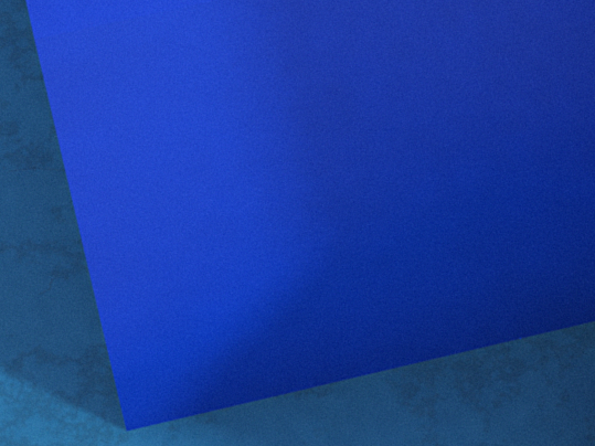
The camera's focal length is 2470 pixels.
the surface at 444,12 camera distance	0.742 metres.
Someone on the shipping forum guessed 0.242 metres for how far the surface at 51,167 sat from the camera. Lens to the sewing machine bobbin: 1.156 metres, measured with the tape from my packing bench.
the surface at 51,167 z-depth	0.959 metres.
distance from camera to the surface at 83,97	0.735 metres.
